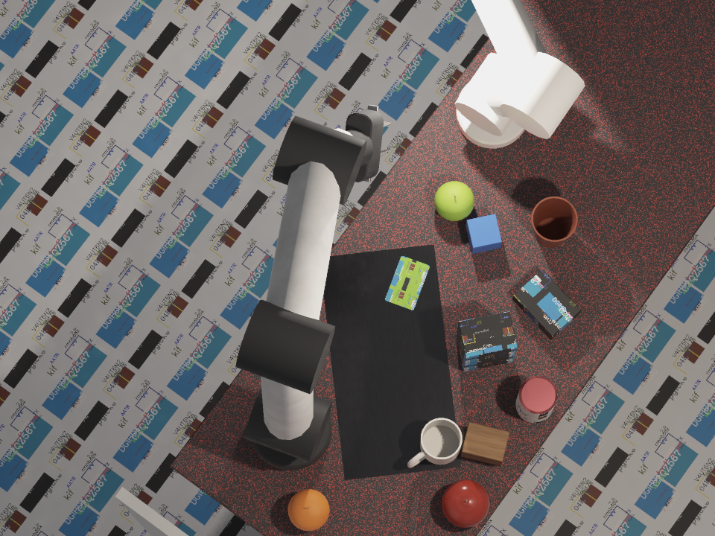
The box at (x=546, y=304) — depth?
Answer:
~15.2 ft
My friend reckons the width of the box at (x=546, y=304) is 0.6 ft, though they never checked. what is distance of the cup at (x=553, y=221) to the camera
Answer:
~15.5 ft
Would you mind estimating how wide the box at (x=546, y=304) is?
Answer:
~0.3 ft
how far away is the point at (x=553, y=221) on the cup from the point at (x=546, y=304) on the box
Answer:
~0.5 ft
